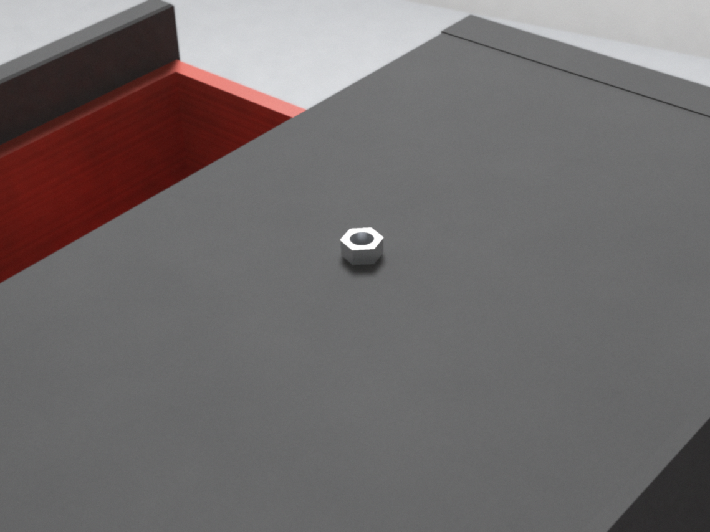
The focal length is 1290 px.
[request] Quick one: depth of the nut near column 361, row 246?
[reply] About 33.1 centimetres
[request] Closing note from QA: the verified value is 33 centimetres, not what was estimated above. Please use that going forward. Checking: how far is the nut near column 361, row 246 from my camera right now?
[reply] 33 centimetres
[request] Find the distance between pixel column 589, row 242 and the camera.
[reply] About 33.8 centimetres
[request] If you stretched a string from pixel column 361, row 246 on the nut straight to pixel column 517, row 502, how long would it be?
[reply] About 9.2 centimetres
